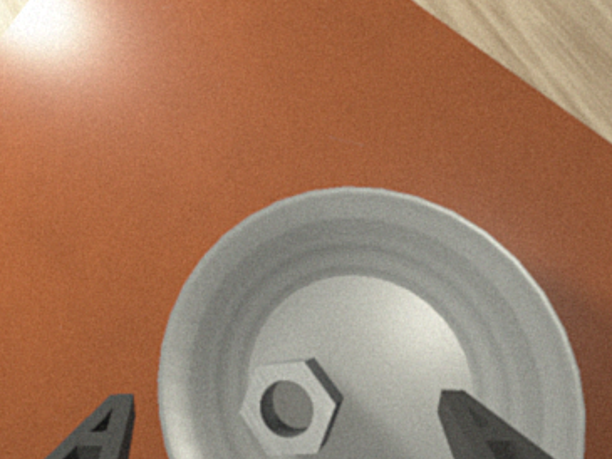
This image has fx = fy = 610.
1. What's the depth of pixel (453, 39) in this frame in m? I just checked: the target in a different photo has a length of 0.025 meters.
0.297
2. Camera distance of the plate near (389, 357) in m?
0.287
